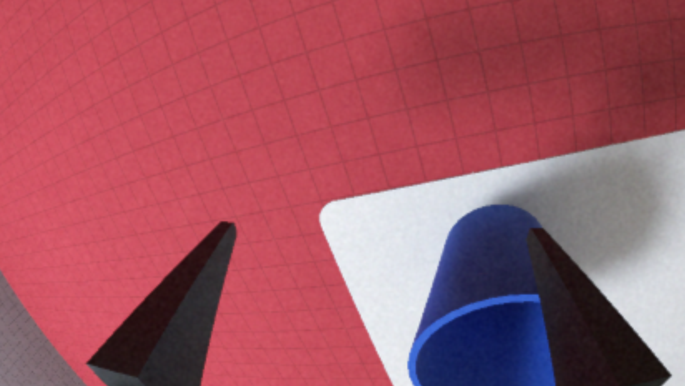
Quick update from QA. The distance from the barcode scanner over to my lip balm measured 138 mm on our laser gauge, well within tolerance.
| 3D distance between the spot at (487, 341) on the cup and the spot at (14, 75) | 368 mm |
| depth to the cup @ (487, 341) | 180 mm |
